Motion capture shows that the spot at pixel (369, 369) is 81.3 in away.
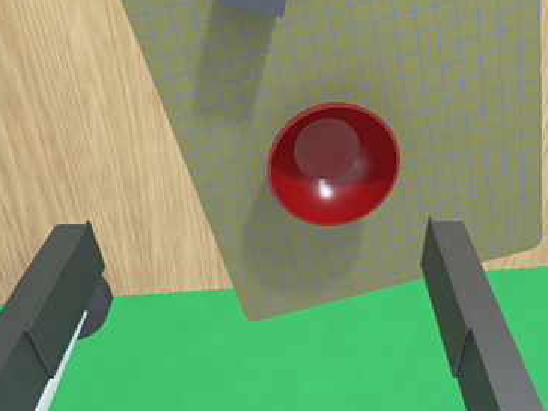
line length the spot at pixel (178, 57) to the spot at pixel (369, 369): 73.5 in
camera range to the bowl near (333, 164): 21.4 in
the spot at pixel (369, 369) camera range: 81.3 in
